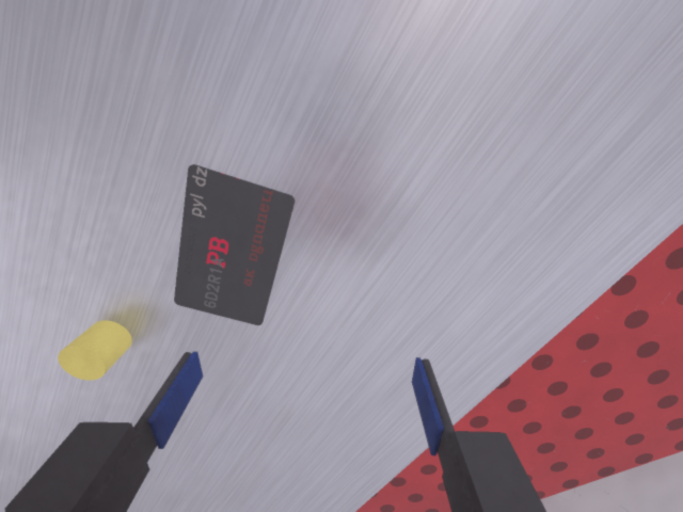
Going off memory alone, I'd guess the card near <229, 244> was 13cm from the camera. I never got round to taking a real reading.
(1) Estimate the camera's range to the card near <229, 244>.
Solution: Roughly 16.1cm
